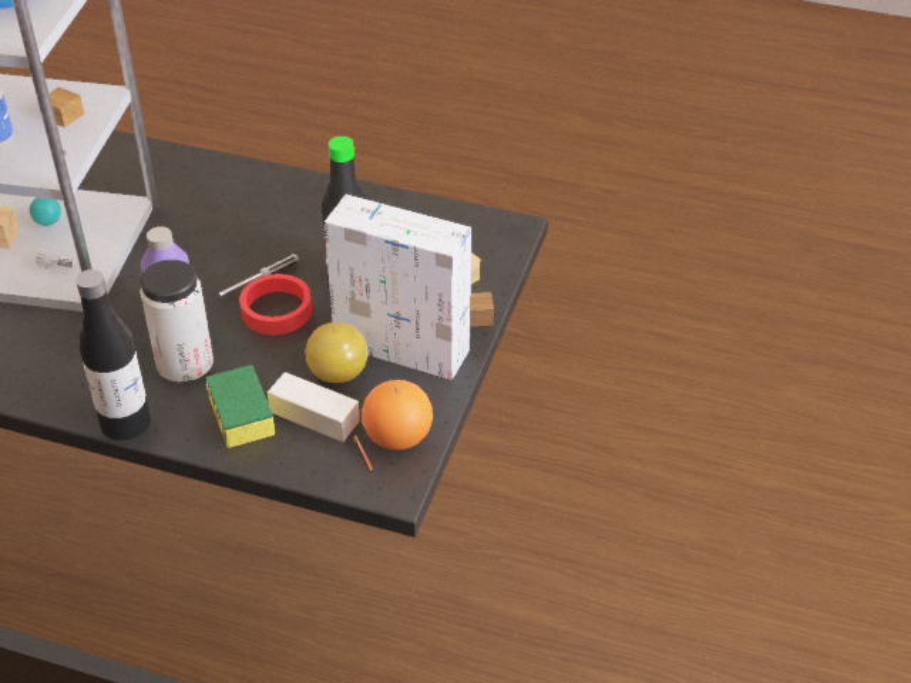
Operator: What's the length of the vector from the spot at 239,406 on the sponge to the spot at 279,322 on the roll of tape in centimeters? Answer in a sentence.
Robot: They're about 17 cm apart.
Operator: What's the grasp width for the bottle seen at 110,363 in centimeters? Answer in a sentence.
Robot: That'd be about 6 cm.
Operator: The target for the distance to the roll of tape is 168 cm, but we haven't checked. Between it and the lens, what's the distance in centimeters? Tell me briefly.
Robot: Roughly 169 cm from the viewpoint.
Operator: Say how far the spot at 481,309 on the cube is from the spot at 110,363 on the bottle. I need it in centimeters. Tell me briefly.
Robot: Close to 48 cm.
